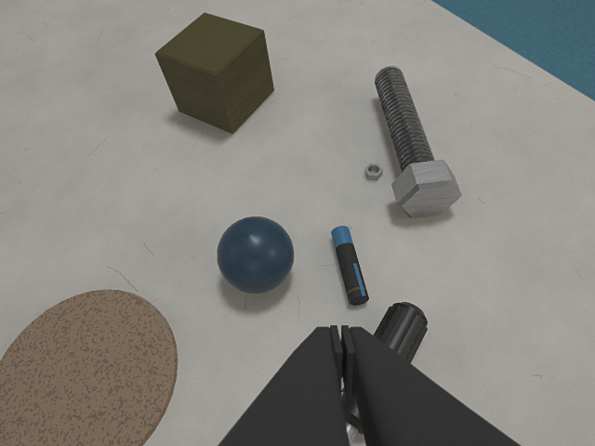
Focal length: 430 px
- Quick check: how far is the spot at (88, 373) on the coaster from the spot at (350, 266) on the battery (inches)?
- ~5.6 in
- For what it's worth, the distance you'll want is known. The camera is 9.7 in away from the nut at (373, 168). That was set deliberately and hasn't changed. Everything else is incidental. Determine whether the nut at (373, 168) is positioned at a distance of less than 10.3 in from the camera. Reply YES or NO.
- YES
